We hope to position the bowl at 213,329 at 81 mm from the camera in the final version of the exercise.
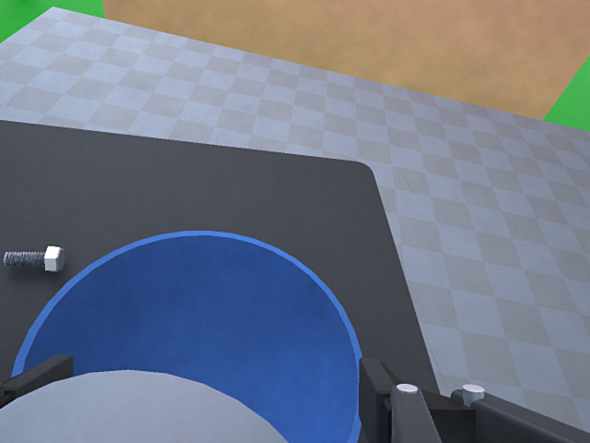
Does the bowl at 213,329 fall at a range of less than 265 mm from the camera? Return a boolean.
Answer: true
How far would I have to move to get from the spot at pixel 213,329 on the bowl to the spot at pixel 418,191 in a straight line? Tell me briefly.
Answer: About 205 mm apart.
